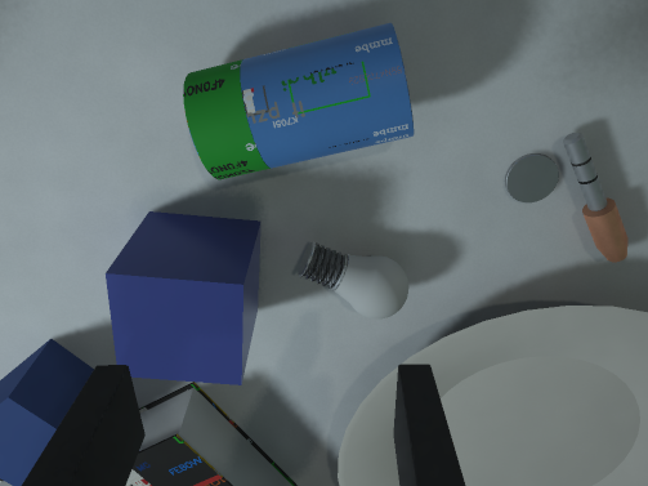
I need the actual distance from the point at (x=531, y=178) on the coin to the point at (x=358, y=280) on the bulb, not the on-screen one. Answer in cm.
7
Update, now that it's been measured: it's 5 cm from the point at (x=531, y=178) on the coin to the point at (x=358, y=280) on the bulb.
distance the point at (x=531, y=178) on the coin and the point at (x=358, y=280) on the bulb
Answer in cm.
5
